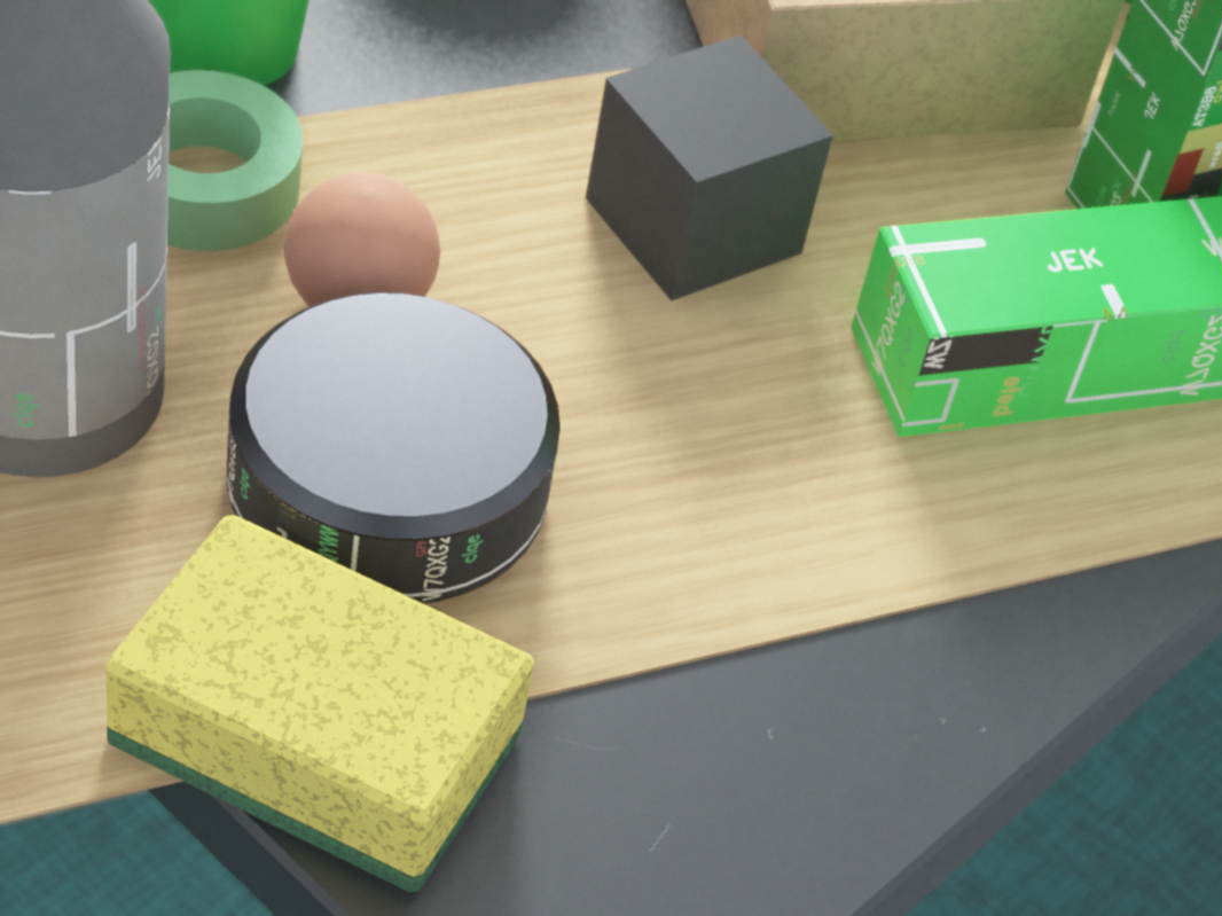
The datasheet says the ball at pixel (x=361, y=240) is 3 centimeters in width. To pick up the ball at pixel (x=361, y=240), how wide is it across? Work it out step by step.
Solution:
Actual span = 3.0 cm (from the question)
No estimate is needed, so the answer is 3.0 cm.
